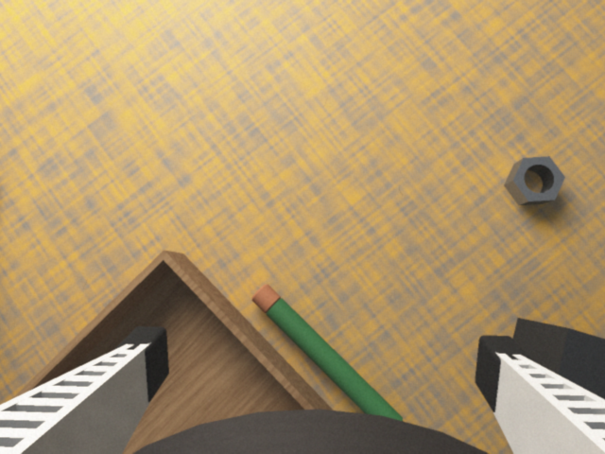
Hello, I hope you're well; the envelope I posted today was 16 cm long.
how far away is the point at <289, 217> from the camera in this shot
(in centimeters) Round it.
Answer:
26
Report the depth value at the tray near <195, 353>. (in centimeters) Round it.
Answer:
25
